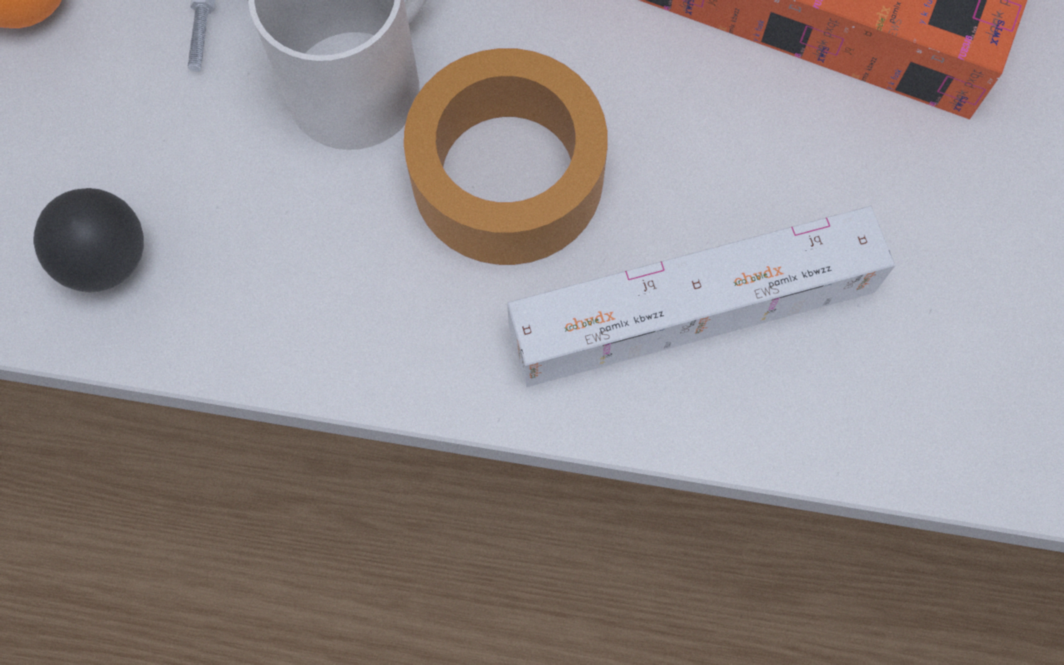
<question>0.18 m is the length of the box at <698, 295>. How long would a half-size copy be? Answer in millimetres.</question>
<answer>90</answer>
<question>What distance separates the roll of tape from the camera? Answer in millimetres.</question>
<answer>614</answer>
